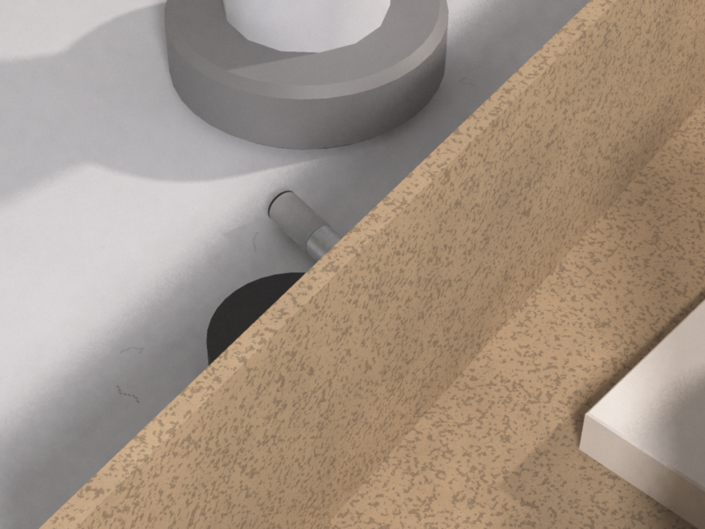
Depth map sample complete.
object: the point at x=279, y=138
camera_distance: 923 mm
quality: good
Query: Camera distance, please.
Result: 923 mm
